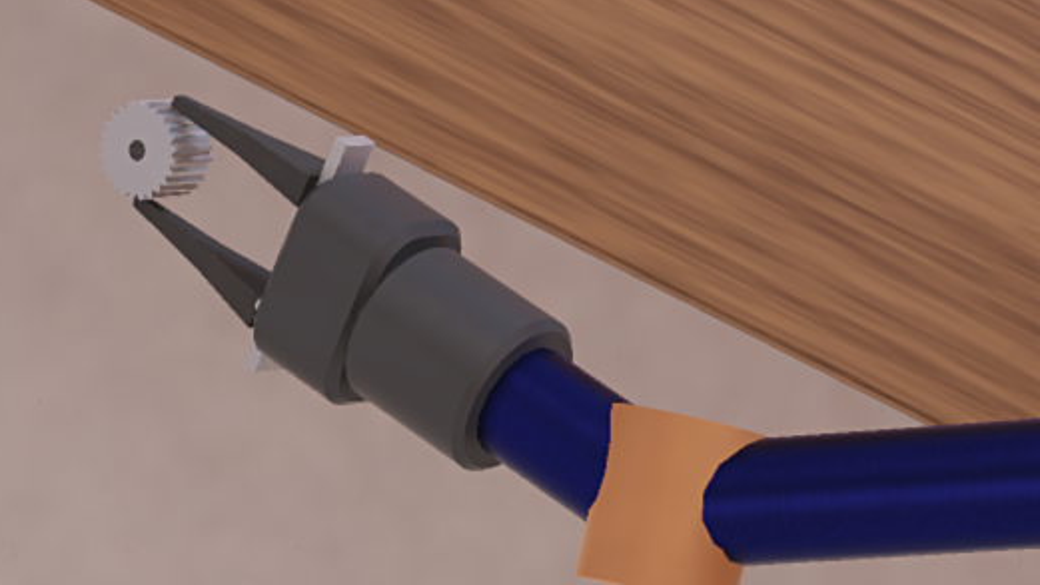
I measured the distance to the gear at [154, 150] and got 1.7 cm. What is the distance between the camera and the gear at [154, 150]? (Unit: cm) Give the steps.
1.7 cm can't be right, so I'll go by the picture.
Actual span ~ 3.8 cm
Edge pixels: (104, 149), (210, 149)
Apparent span = 210 - 104 = 106 px
Focal length ~ 4930 px
Distance = focal length * actual span / apparent span = 4930 * 3.8 / 106 = 176.7 cm
